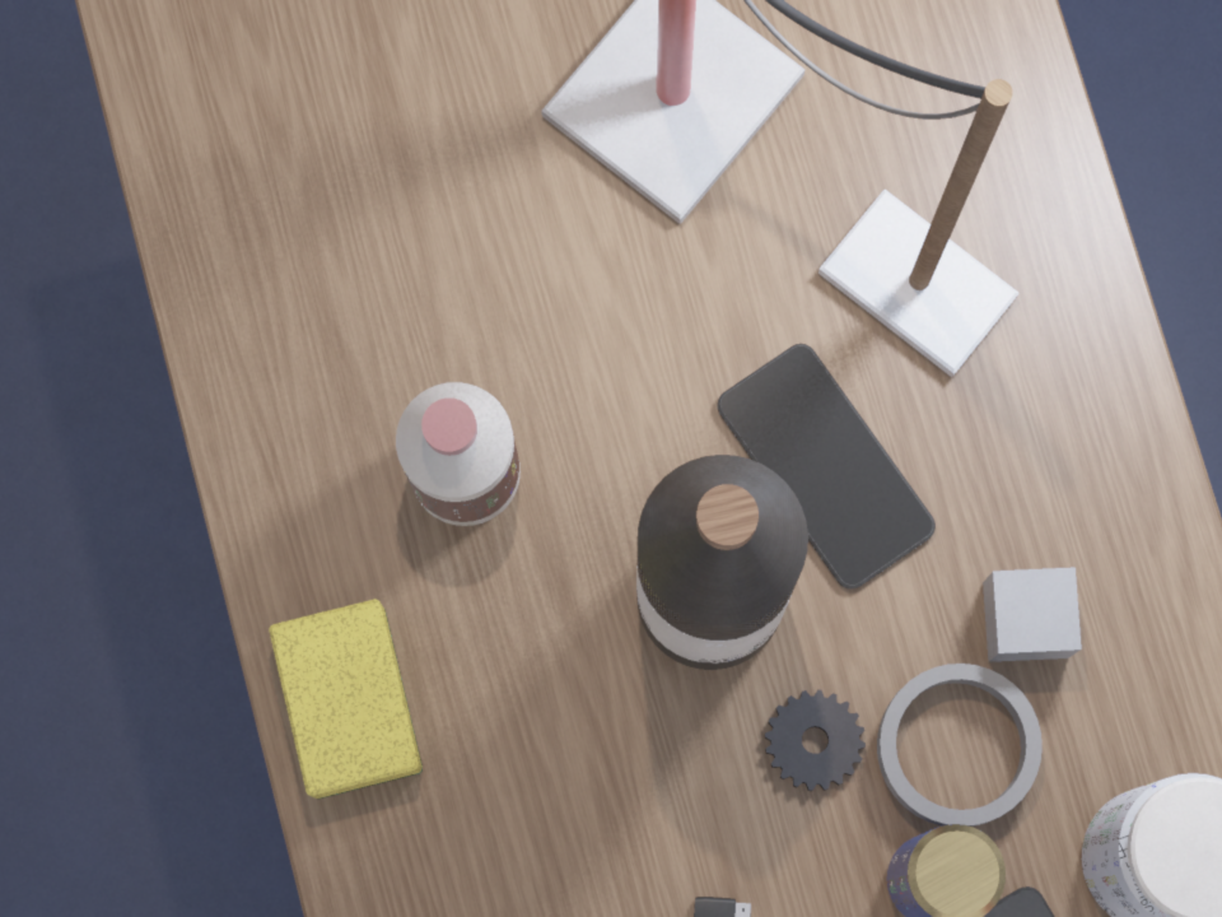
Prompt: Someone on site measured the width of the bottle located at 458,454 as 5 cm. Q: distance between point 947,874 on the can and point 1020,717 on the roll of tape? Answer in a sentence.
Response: Taking depth into account, point 947,874 on the can and point 1020,717 on the roll of tape are 12 cm apart.

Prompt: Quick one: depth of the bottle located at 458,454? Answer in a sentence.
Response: The camera sees the bottle located at 458,454 at a depth of 119 cm.

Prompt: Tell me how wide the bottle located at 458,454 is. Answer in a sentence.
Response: The bottle located at 458,454 measures 5 cm across.

